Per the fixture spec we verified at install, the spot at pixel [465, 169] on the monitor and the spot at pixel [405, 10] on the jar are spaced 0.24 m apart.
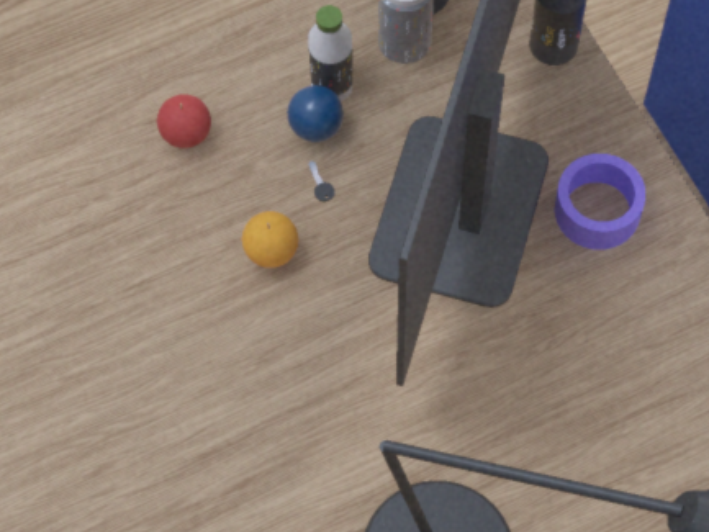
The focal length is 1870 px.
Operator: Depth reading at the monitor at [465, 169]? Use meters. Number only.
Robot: 2.04
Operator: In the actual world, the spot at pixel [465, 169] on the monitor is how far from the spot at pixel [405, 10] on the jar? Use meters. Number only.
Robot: 0.24
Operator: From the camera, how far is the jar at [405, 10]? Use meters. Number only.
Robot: 2.17
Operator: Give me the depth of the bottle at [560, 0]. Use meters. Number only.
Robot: 2.15
